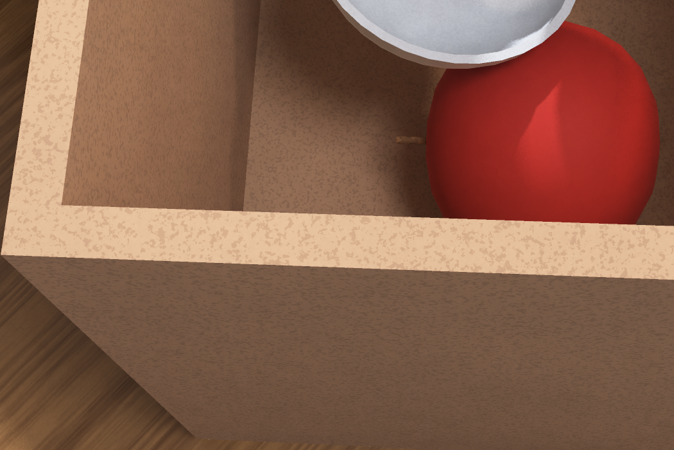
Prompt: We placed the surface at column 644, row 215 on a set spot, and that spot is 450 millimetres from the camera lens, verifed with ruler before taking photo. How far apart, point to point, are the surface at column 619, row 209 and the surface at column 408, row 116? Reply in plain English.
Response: 107 millimetres

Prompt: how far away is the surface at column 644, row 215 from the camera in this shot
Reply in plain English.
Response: According to the information above, 450 millimetres.

